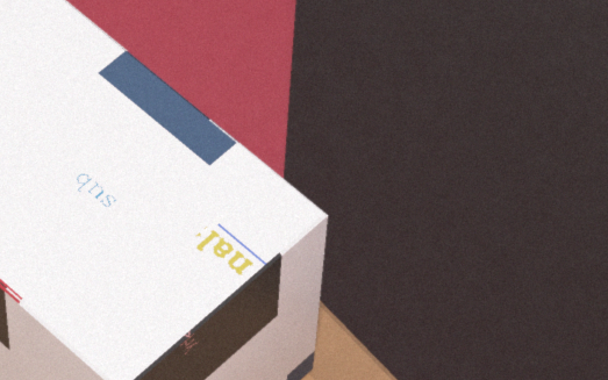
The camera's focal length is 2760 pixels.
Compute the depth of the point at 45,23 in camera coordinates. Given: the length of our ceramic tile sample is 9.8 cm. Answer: 68.8 cm
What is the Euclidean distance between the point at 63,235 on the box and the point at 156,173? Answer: 2.8 cm
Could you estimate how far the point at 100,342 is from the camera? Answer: 64 cm
